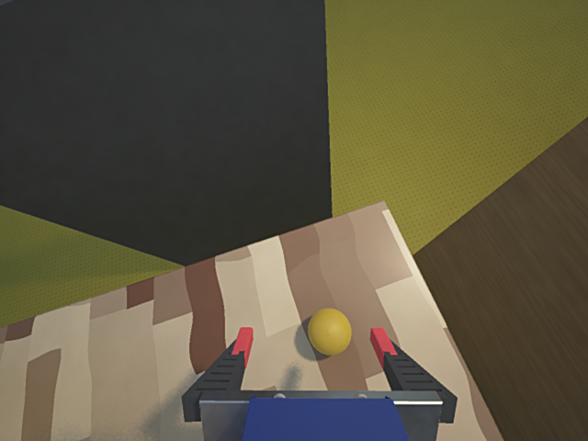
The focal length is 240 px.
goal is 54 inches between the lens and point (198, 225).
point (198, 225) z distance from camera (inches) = 29
